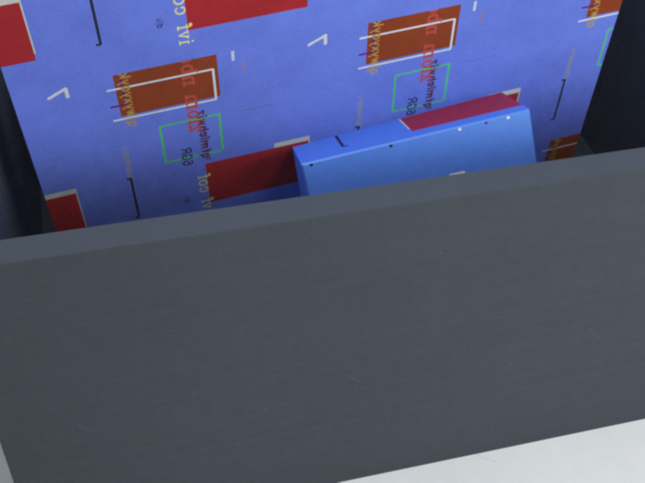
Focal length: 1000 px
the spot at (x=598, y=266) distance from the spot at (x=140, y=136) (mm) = 200
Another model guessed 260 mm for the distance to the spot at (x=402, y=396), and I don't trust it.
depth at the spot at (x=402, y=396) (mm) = 442
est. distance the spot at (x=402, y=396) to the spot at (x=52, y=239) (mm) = 174
